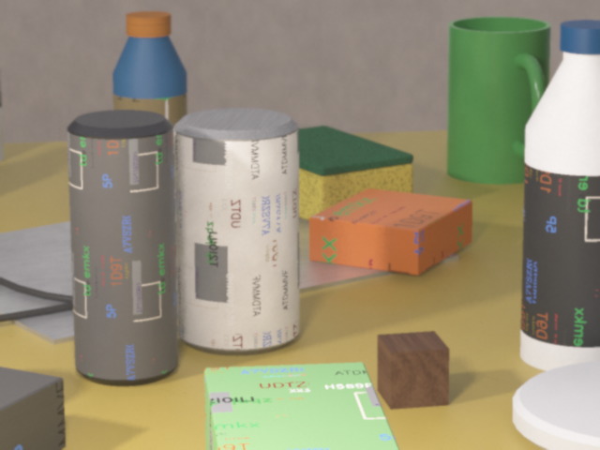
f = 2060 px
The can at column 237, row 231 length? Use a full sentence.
The overall length of the can at column 237, row 231 works out to 132 millimeters.
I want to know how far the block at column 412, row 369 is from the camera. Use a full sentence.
The range from the camera to the block at column 412, row 369 is 1007 millimeters.
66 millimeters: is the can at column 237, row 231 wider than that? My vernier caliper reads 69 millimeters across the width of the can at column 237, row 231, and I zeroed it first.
yes
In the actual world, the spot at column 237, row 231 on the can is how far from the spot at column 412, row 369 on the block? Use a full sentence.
A string stretched from the spot at column 237, row 231 on the can to the spot at column 412, row 369 on the block would measure 135 millimeters.
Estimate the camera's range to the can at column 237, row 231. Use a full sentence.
The can at column 237, row 231 has a depth from the camera of 1136 millimeters.
